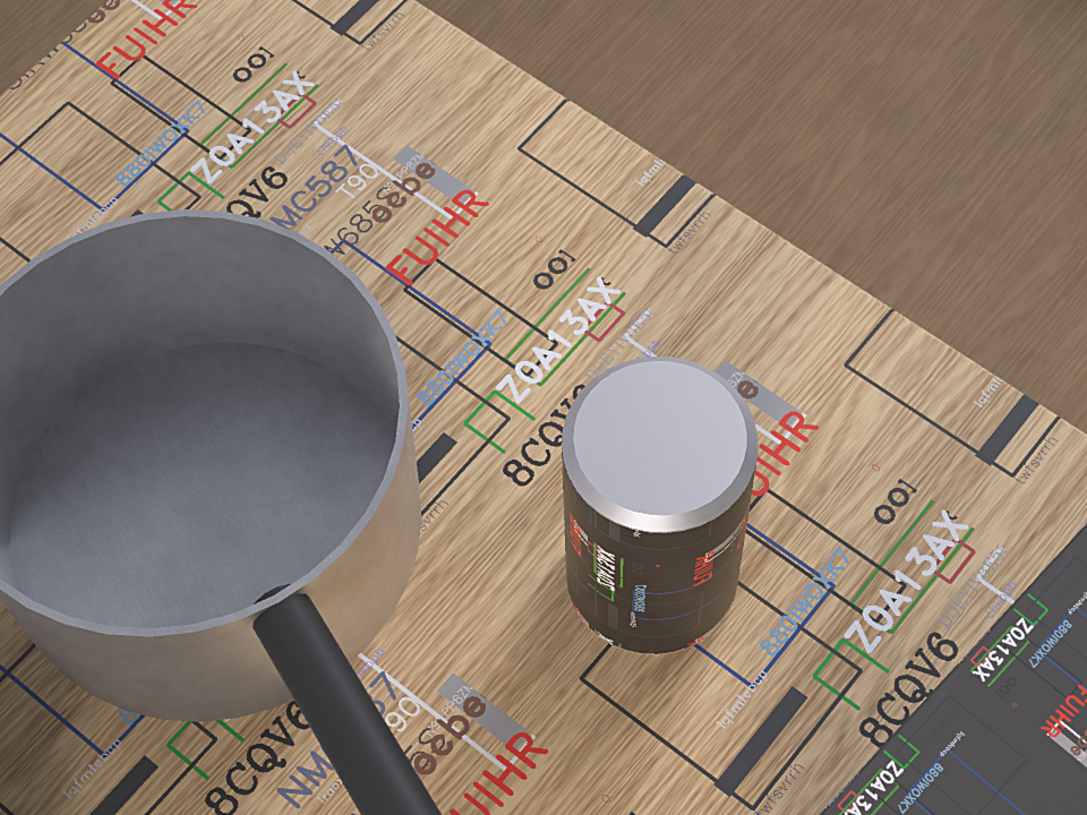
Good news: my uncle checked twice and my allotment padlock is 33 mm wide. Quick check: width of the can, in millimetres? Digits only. 63
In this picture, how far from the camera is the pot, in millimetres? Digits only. 809
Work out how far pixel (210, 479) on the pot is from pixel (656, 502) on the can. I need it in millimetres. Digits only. 219
